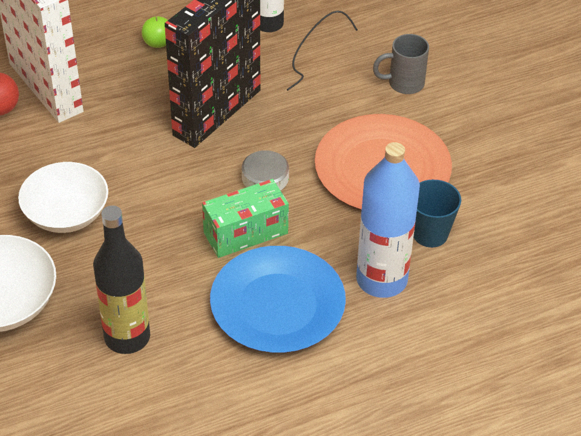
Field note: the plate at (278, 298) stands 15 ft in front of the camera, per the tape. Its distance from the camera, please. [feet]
15
